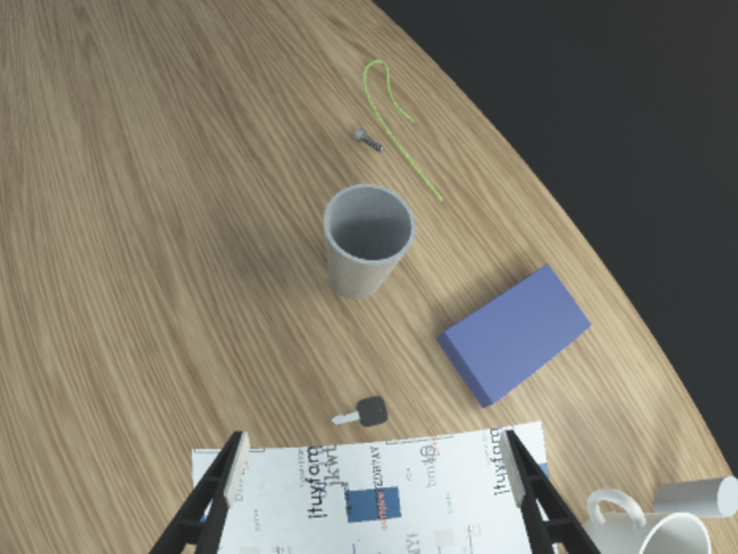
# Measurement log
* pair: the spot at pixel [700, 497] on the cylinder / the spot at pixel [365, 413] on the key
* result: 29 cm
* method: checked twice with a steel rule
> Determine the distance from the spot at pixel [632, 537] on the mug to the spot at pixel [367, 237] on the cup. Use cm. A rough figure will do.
31 cm
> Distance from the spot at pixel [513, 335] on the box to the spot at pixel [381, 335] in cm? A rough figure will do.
11 cm
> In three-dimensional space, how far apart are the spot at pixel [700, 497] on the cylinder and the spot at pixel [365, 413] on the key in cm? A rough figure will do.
29 cm
